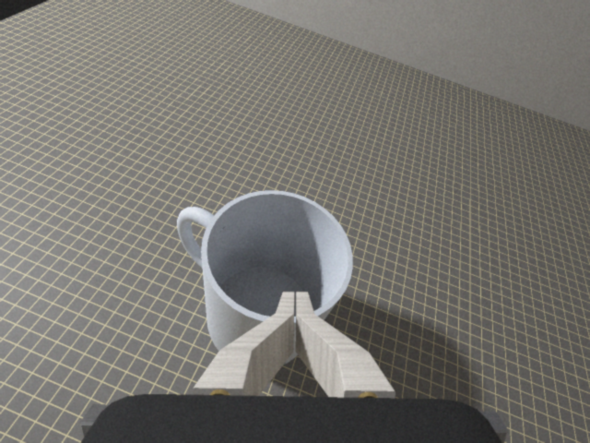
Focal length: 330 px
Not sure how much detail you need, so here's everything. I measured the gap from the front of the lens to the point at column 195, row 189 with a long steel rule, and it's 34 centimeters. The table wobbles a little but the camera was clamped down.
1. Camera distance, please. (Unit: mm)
340 mm
